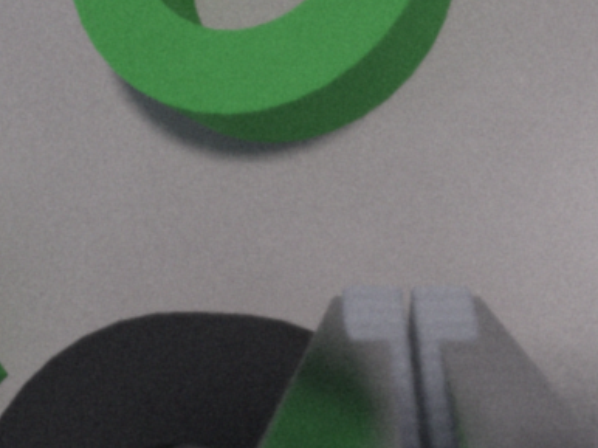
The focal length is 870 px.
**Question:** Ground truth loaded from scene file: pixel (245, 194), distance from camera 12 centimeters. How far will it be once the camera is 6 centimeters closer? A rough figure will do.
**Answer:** 6 centimeters

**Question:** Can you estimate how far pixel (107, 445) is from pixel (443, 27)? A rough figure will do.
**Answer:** Approximately 7 centimeters

